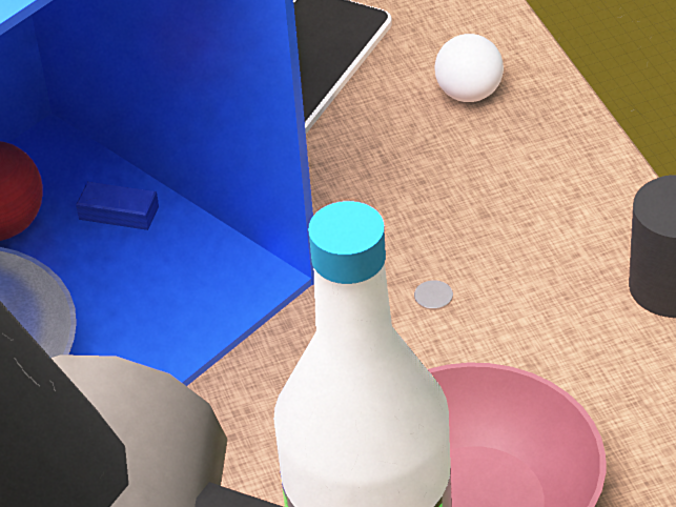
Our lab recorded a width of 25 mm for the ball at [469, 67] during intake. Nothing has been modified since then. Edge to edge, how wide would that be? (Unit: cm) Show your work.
Real size = 2.5 cm (from the question)
So the width is 2.5 cm.
